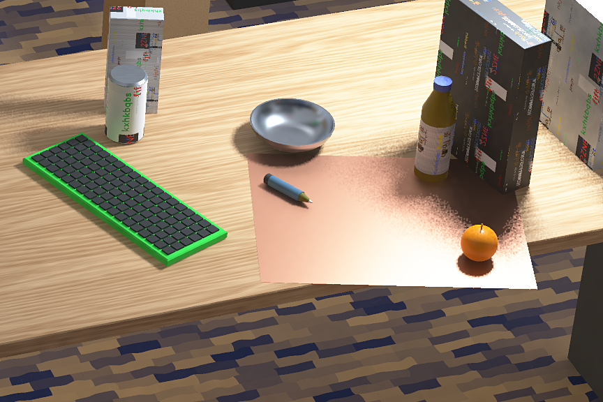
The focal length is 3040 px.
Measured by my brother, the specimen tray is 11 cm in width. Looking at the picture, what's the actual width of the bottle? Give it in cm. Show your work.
Distance ≈ 502.9 cm
Endpoints: (420, 126), (453, 131)
Size in the image = √((453 - 420)² + (131 - 126)²) = 33 px
Actual size = distance × size in the image / focal length = 502.9 × 33 / 3040 = 5.5 cm
